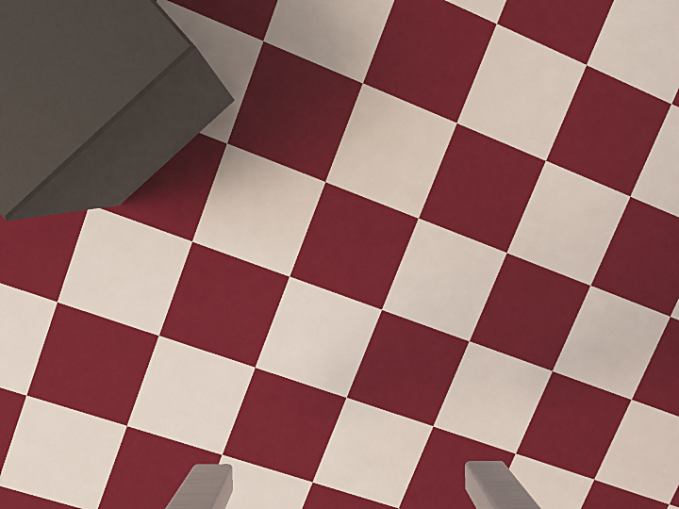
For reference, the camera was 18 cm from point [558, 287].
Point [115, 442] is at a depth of 17.4 cm.
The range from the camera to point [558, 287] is 18 cm.
